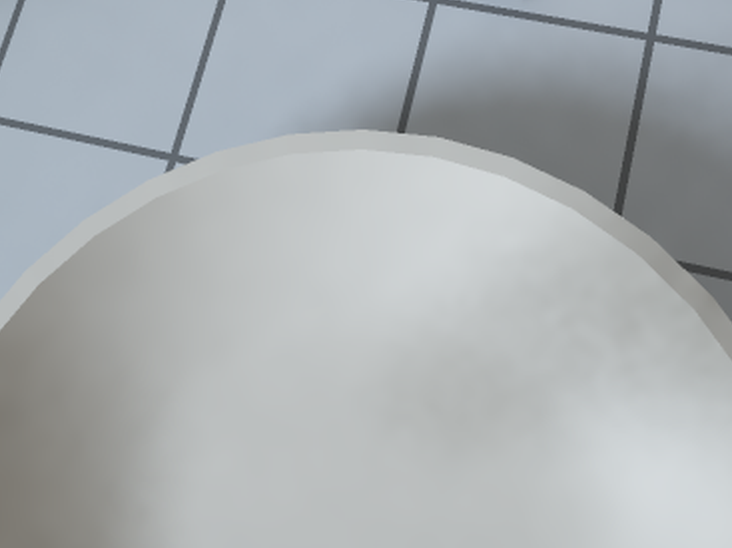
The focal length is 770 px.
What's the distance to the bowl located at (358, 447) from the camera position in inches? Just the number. 4.8
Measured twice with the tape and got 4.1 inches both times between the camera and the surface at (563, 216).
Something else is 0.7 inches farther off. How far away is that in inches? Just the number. 4.8
